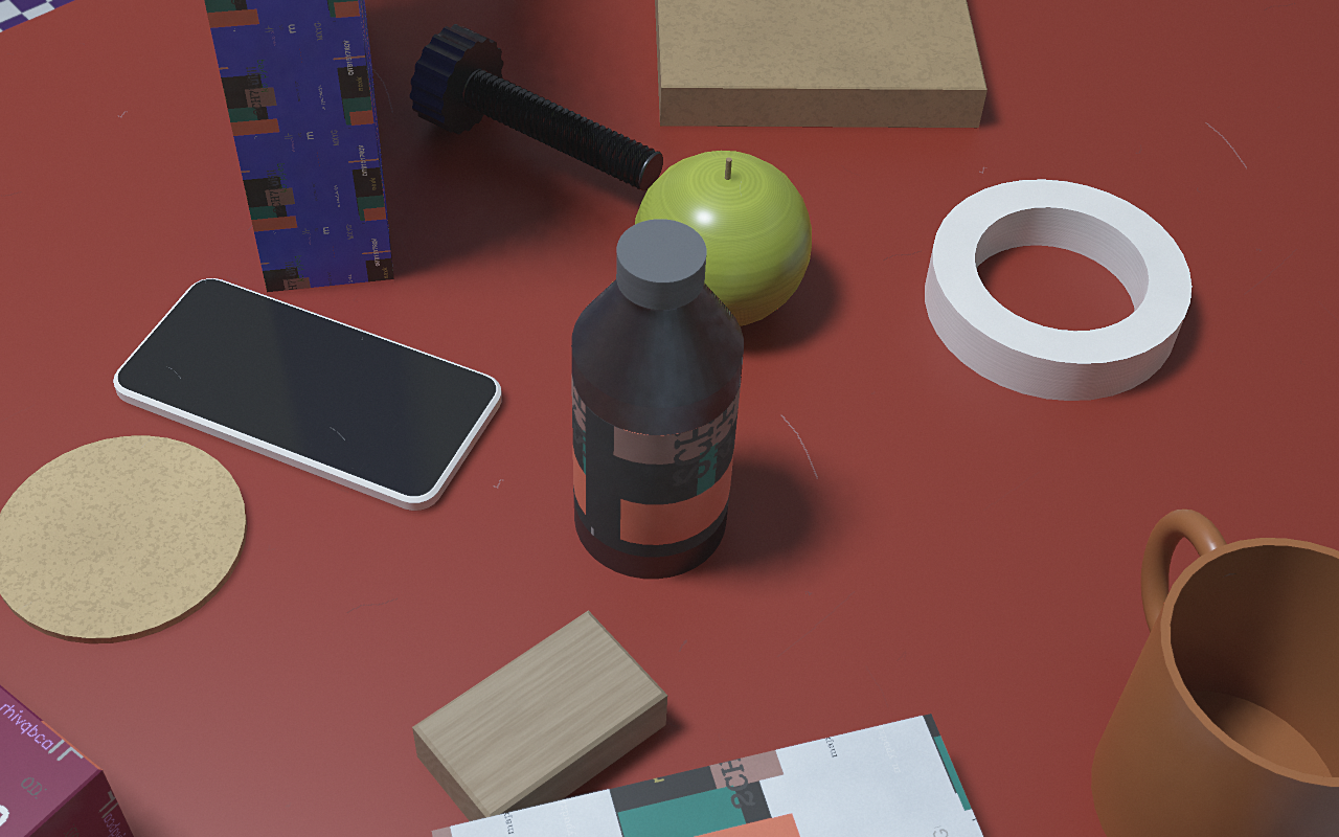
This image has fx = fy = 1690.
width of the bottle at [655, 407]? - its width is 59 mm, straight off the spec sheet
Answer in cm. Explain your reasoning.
Physical size: about 5.9 cm (your figure)
Answer: 5.9 cm
